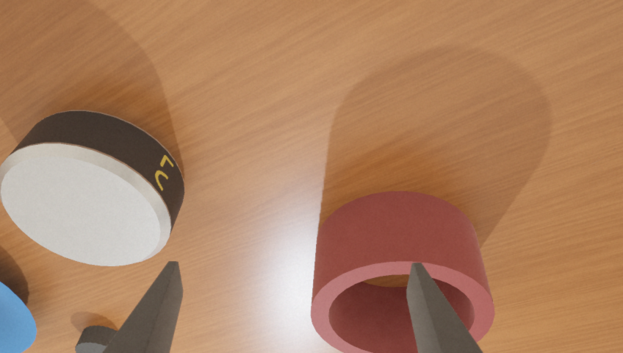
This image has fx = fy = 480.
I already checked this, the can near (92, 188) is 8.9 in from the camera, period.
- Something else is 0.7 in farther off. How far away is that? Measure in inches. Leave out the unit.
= 9.6
